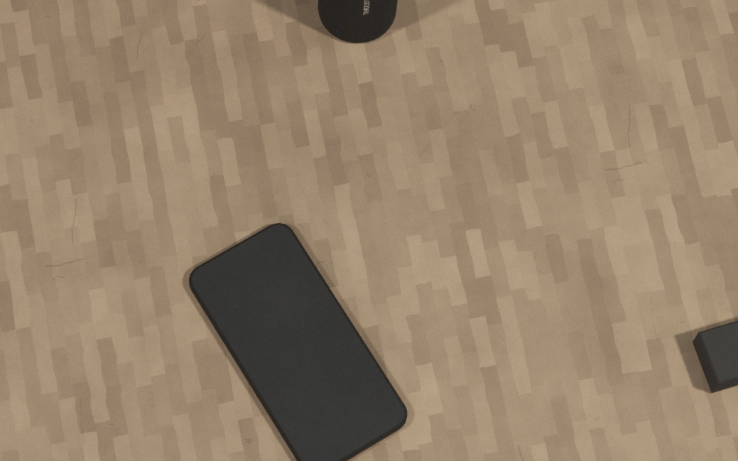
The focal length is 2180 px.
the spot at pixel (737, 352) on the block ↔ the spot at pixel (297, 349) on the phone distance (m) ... 0.28
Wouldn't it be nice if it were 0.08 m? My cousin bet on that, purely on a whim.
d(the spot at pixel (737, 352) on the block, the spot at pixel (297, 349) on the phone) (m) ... 0.28
